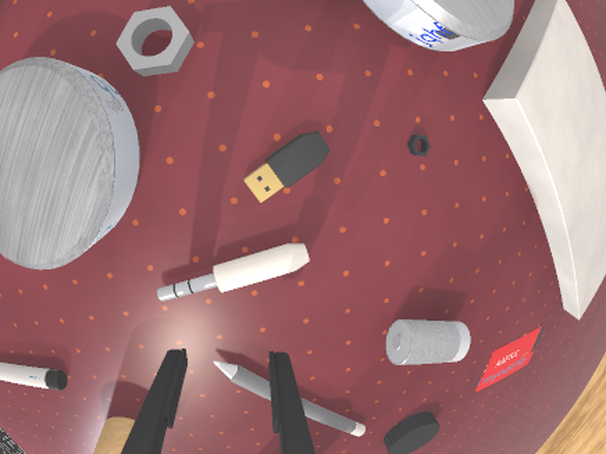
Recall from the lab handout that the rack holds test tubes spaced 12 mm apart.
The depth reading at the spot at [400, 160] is 133 mm.
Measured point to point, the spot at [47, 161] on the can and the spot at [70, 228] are 25 mm apart.
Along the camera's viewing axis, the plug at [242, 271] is 120 mm out.
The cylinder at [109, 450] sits 118 mm from the camera.
